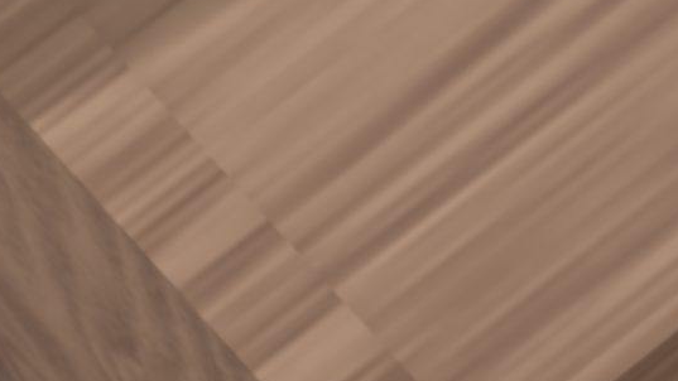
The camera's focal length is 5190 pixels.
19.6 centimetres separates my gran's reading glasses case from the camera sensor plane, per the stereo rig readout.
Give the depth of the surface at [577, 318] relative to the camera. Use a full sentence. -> The surface at [577, 318] sits 69 centimetres from the camera.
